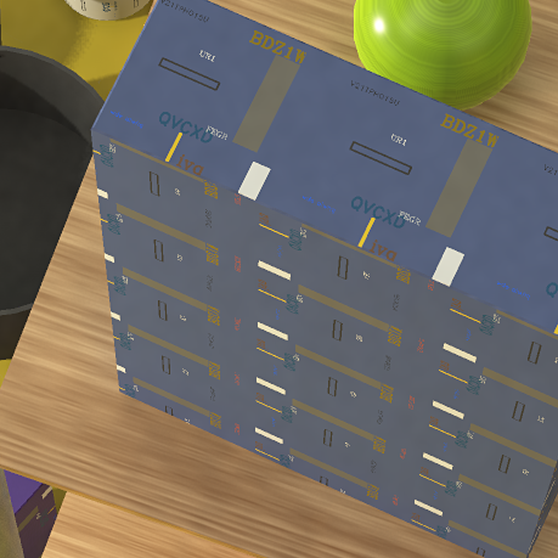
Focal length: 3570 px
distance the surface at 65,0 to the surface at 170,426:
77 centimetres
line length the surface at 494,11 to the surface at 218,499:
23 centimetres
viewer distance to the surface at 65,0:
223 centimetres
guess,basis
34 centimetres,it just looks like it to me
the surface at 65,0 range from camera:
223 centimetres
